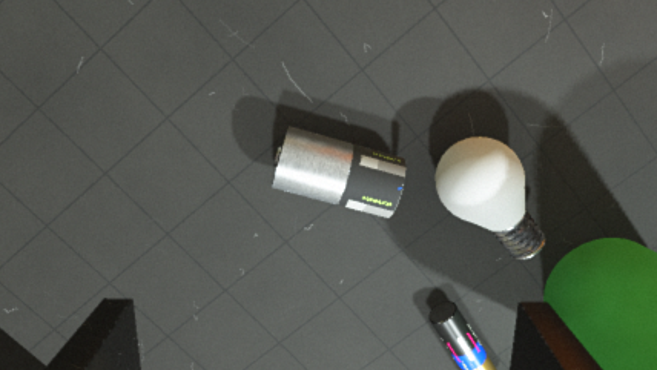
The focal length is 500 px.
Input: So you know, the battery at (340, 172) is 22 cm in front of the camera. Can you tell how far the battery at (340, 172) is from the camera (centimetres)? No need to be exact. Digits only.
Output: 22
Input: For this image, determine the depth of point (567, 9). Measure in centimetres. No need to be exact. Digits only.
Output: 23
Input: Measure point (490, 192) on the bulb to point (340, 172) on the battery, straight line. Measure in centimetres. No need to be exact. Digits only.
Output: 6
